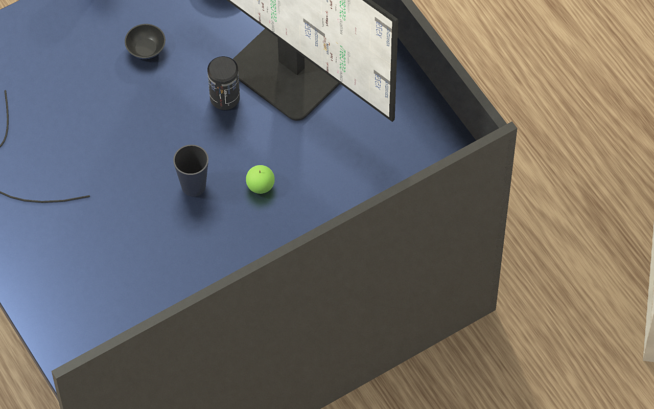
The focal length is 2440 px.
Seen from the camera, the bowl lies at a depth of 5.44m.
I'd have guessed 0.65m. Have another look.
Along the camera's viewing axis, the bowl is 5.44m out.
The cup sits 5.24m from the camera.
